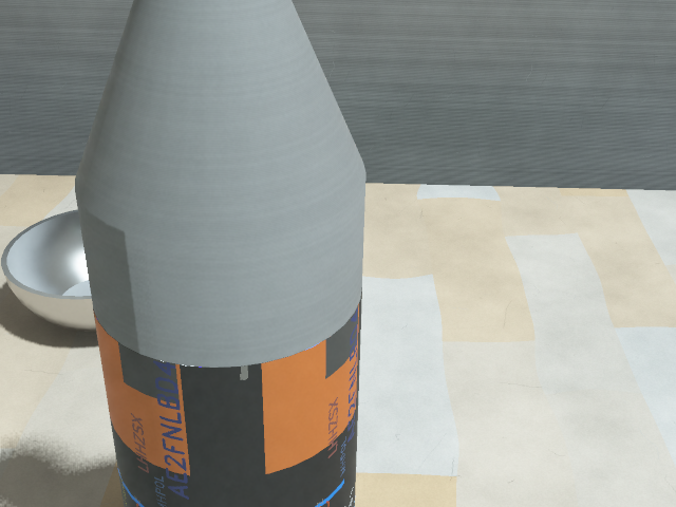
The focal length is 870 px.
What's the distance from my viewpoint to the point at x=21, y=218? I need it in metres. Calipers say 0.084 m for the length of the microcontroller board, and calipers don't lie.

roughly 0.593 m

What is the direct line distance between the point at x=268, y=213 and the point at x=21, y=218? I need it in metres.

roughly 0.44 m

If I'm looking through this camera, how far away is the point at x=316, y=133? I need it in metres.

roughly 0.208 m

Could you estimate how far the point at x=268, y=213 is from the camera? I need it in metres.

roughly 0.201 m

